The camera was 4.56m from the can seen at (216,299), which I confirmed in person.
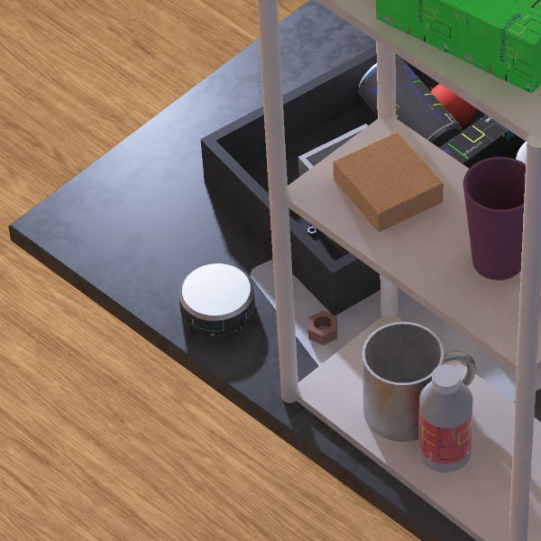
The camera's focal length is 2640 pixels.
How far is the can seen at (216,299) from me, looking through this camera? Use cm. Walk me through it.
Distance: about 456.0 cm (from the question)
There's nothing to calculate: the depth is 456.0 cm.
